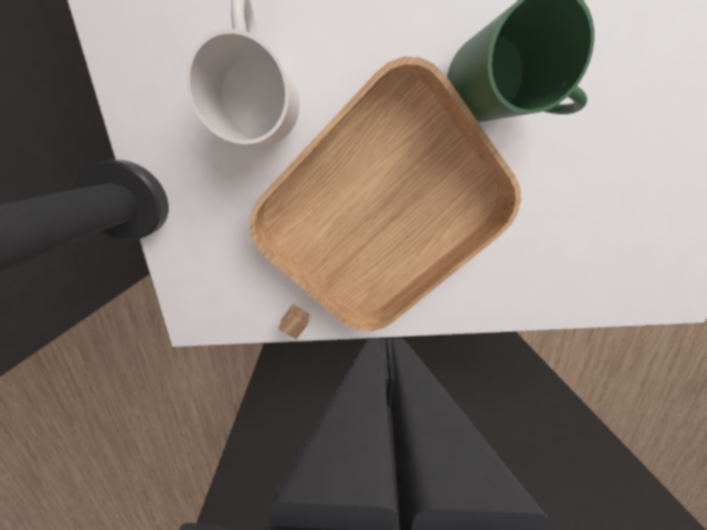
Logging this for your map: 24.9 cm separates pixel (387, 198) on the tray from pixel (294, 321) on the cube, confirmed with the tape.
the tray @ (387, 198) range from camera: 45.2 cm.
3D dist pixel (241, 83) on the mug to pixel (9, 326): 57.6 cm.
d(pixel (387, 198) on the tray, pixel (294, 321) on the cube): 24.9 cm.
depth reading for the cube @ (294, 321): 48.9 cm.
